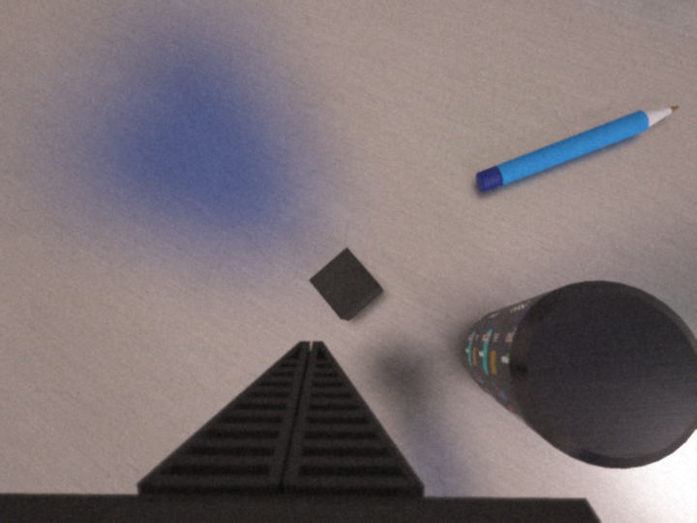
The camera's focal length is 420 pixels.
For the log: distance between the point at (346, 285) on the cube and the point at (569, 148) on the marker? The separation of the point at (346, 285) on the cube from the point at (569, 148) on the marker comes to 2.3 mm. About 157 mm, going by the photo. Is 2.3 mm a typo?
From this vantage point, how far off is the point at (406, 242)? It's 269 mm away.
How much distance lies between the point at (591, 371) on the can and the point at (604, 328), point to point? Approximately 13 mm.
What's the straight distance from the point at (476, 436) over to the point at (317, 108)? roughly 238 mm
